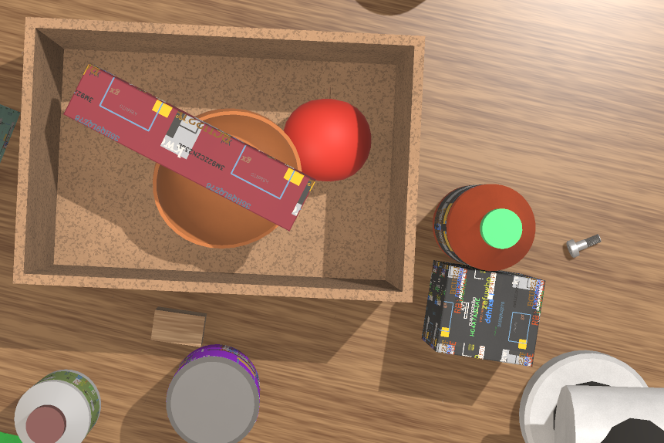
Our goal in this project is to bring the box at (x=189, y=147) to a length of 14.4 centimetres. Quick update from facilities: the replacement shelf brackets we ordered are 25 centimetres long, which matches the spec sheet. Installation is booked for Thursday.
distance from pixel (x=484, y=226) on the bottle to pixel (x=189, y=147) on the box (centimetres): 23.3
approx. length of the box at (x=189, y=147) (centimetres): 19.5
